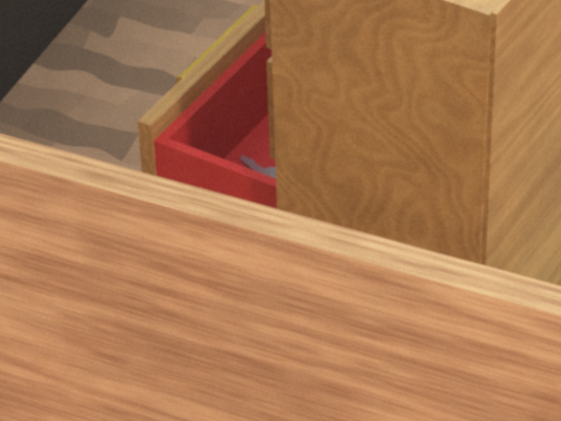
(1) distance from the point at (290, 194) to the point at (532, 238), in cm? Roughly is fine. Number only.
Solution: 18
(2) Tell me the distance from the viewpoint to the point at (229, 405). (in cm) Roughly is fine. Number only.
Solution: 128
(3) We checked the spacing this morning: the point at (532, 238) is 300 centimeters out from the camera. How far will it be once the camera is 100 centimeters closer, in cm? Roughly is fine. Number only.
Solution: 200
